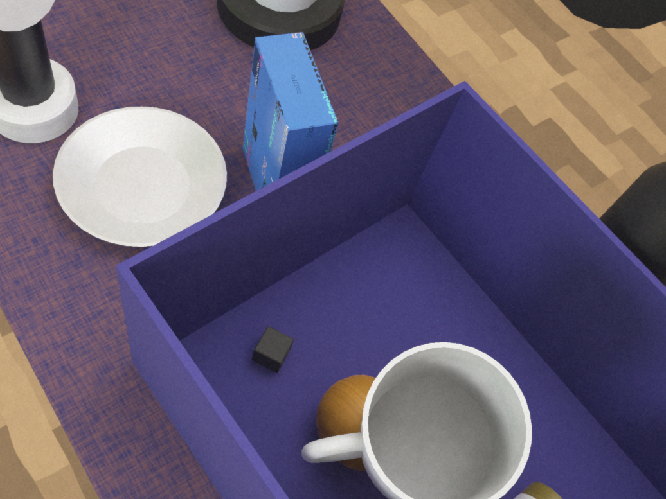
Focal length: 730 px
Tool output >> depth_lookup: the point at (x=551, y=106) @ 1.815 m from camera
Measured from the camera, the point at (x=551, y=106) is 1.815 m away.
